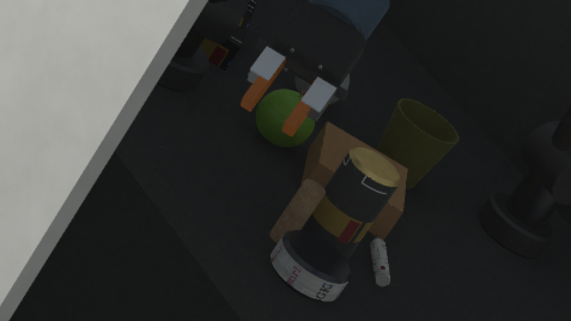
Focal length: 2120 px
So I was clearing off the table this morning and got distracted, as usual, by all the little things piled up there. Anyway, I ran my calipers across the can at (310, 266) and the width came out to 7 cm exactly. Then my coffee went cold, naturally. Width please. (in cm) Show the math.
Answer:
Actual size = 7.0 cm (your figure)
No estimate is needed, so the answer is 7.0 cm.
